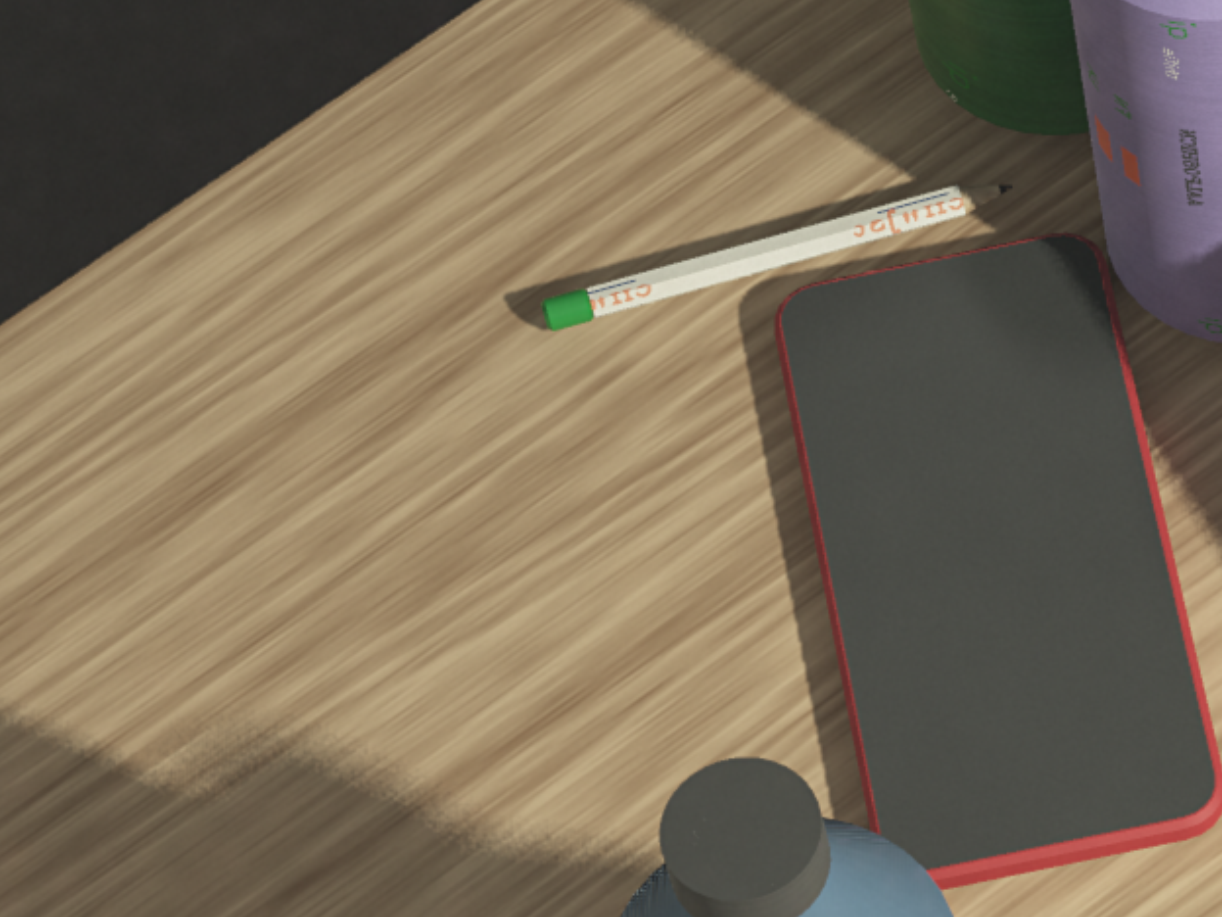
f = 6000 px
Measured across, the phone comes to 0.08 m.
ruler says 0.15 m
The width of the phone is 0.15 m.
